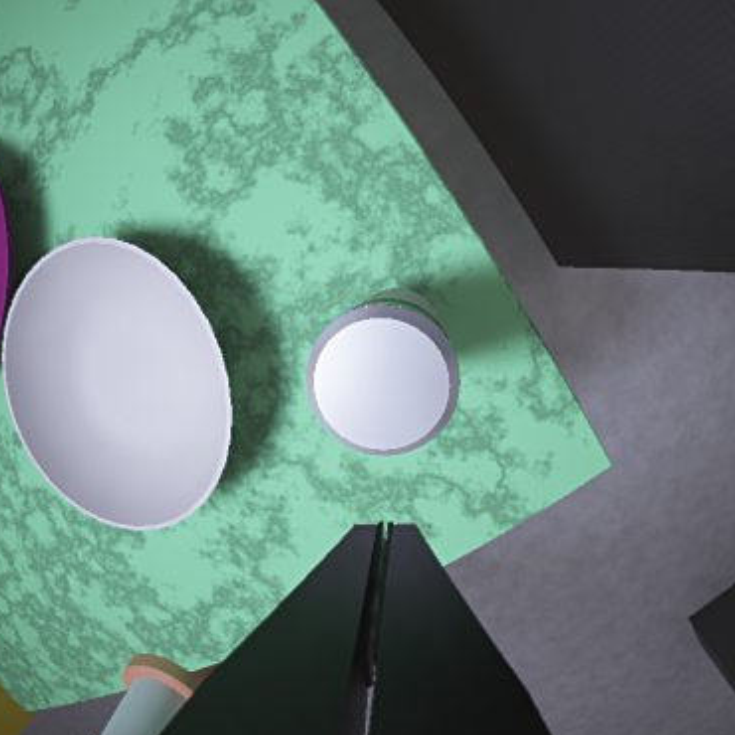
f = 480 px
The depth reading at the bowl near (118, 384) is 31.2 cm.
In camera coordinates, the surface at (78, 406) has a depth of 31.1 cm.
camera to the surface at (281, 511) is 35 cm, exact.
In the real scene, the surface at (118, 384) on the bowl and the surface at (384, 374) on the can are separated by 26.2 cm, point to point.
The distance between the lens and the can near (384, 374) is 17 cm.
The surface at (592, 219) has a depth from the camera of 80 cm.
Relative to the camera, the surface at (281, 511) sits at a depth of 35 cm.
